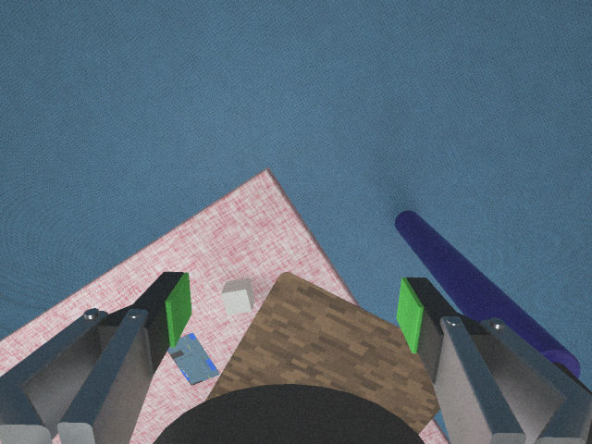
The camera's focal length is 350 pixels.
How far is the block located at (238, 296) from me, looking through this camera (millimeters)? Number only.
483

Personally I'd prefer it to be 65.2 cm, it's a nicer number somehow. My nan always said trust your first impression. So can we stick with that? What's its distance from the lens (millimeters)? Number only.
483

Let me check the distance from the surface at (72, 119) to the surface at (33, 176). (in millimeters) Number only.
254

